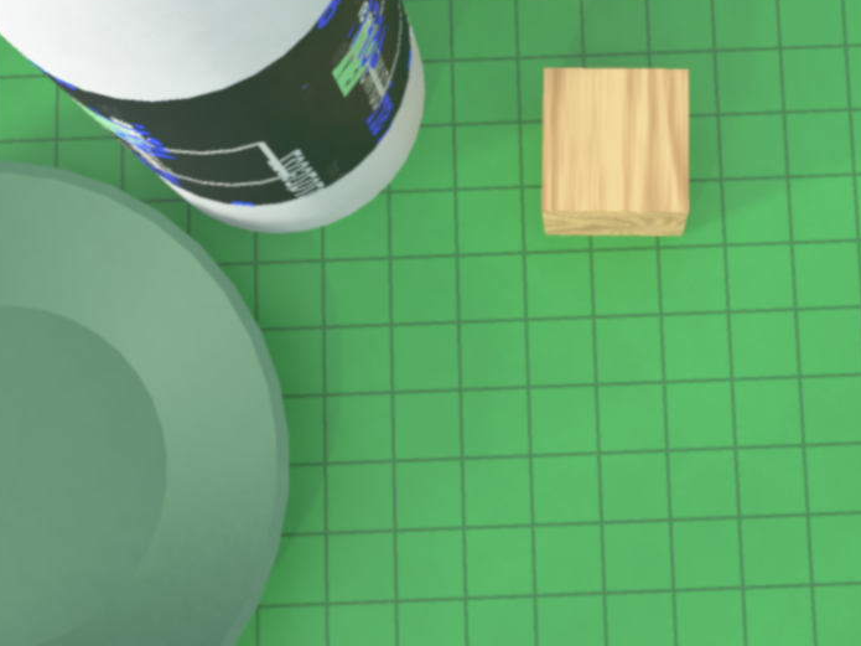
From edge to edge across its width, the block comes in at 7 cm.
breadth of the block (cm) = 7
